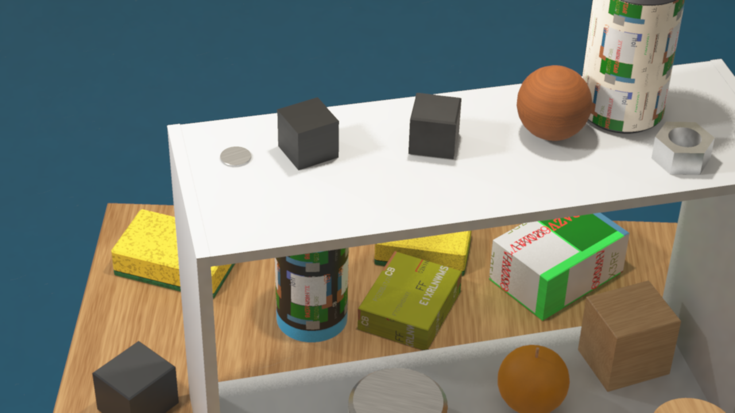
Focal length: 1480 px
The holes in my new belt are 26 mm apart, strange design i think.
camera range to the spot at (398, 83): 2815 mm
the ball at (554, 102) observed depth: 1085 mm
